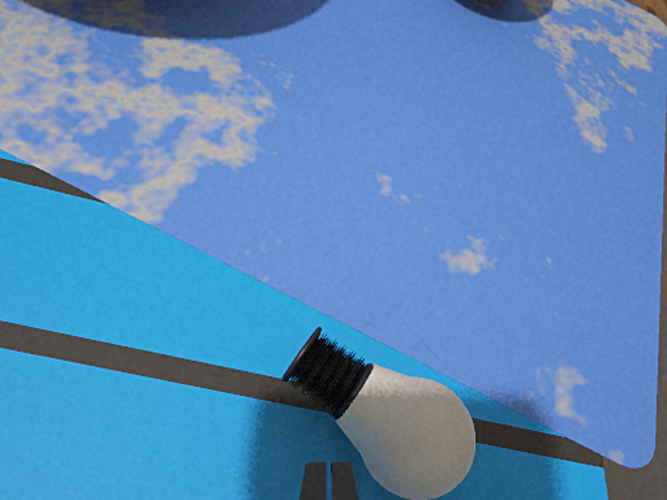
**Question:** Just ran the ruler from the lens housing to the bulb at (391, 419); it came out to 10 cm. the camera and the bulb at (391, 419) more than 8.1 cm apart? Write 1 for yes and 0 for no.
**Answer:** 1

